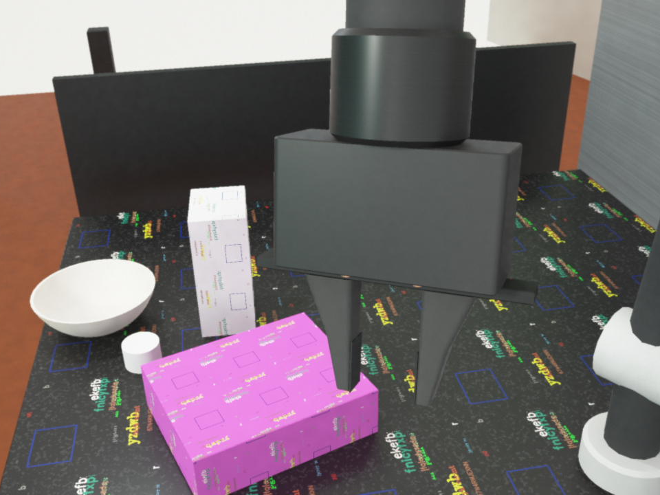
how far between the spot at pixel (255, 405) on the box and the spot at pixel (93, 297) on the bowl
367 mm

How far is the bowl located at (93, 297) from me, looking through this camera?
982 mm

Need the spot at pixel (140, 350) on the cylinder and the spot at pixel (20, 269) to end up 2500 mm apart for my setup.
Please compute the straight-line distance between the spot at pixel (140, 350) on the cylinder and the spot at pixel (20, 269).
2361 mm

